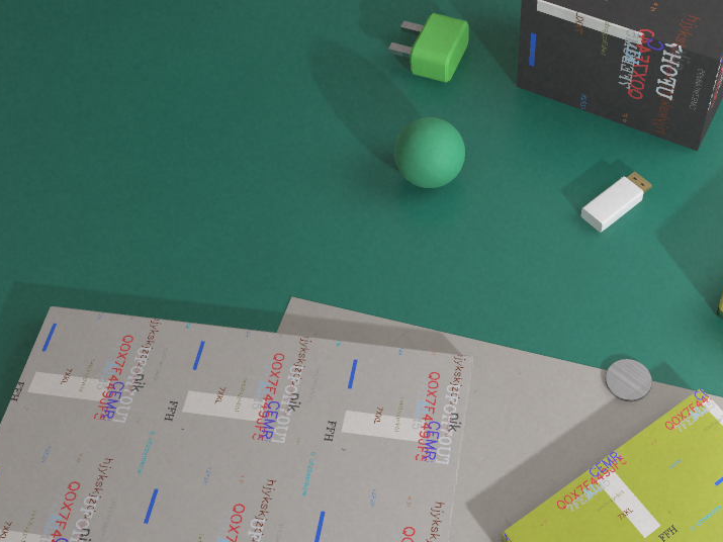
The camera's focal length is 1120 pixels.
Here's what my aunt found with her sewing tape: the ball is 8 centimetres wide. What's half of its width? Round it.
4 centimetres
